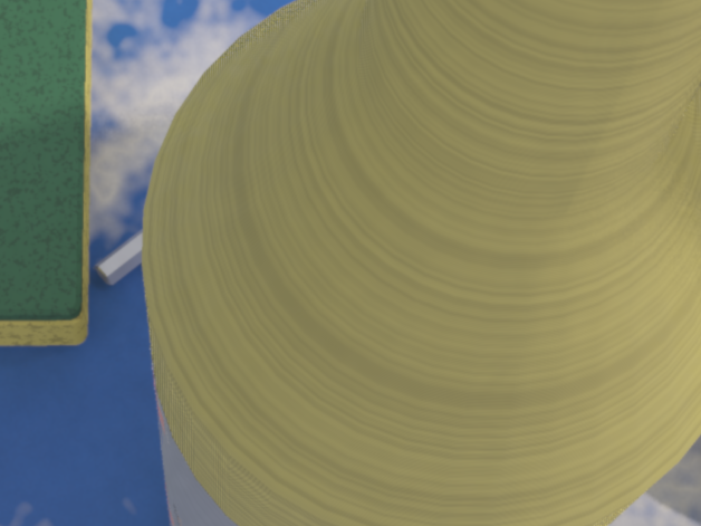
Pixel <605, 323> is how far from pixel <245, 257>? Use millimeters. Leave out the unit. 39
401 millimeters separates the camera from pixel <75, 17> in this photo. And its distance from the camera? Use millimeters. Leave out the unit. 401
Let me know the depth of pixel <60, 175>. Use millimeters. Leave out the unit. 388
